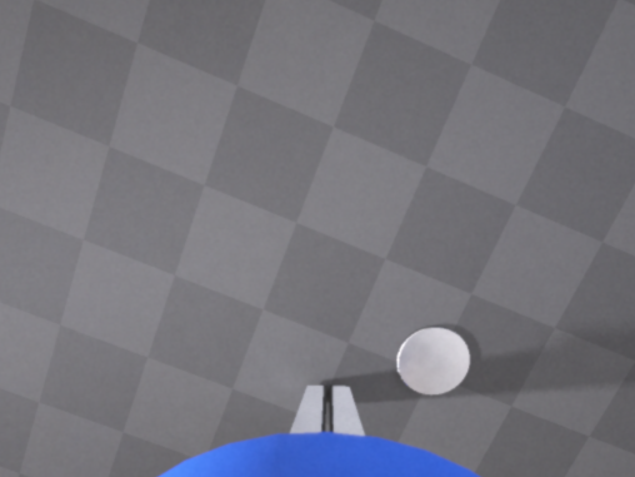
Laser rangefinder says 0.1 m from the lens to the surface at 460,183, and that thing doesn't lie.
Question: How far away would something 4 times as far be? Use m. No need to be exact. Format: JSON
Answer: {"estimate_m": 0.4}

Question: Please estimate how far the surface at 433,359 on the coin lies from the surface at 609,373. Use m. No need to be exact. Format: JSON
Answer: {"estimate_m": 0.05}

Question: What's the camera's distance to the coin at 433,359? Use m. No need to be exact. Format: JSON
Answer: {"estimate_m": 0.1}

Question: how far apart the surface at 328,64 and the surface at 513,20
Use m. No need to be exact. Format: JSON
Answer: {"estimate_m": 0.05}

